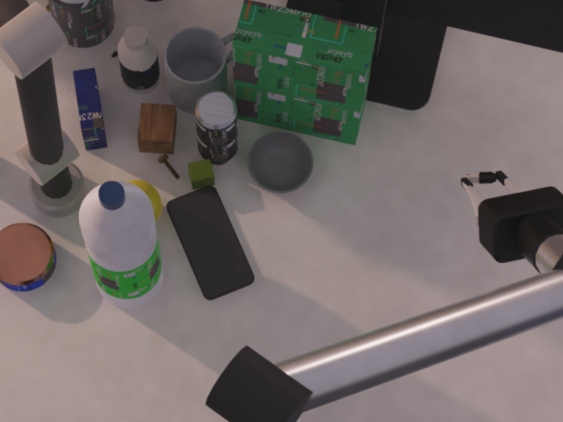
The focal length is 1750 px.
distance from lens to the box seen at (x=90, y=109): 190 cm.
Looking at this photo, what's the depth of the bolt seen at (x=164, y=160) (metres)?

It's 1.94 meters away.

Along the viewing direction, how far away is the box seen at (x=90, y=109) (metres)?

Depth: 1.9 meters.

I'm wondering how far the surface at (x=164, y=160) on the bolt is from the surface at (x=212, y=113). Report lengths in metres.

It comes to 0.12 meters.

